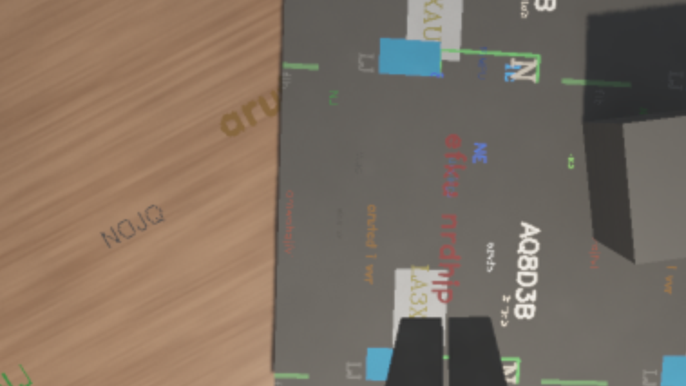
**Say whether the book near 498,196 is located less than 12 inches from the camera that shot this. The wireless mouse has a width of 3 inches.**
yes

